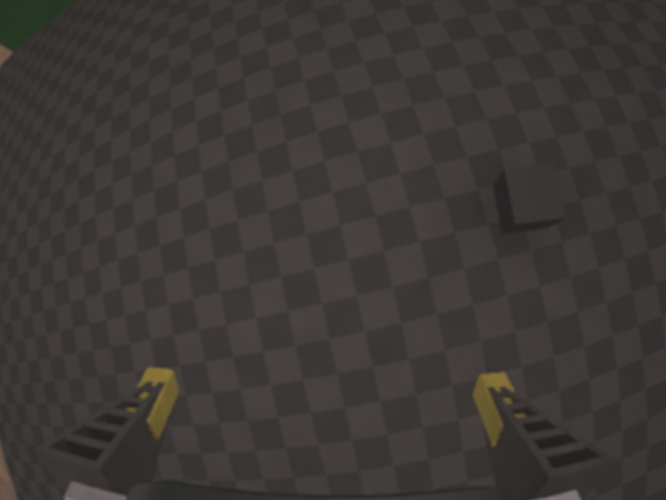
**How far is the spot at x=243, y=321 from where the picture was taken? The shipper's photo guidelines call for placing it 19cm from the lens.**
25.9cm

